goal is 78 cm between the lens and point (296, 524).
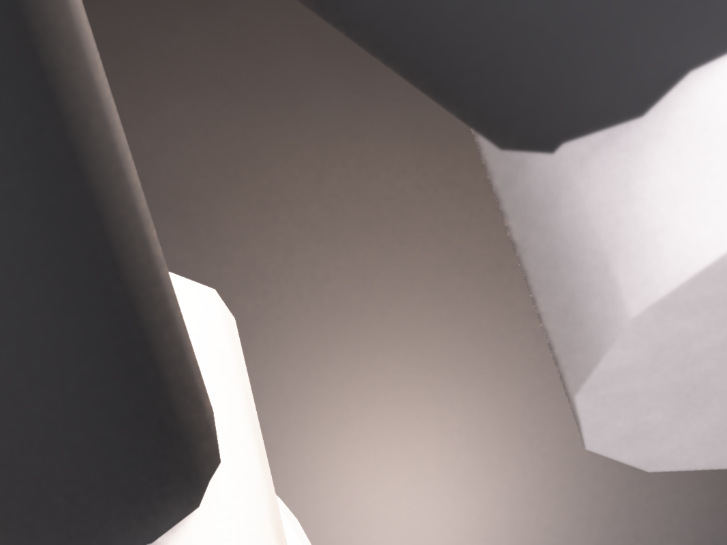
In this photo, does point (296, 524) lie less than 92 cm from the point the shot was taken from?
yes
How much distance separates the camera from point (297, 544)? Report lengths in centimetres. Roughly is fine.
59 cm.
